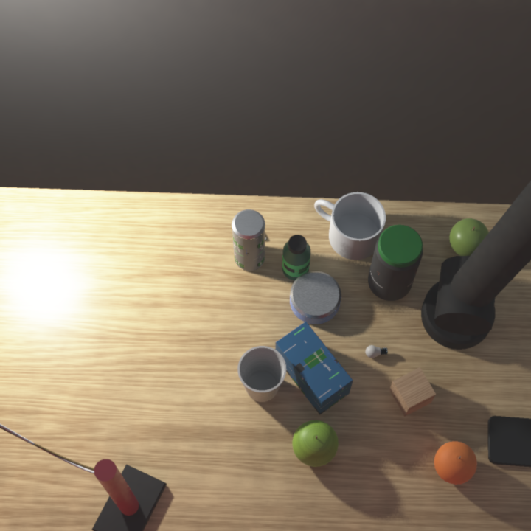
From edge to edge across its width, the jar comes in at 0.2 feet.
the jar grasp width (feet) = 0.2
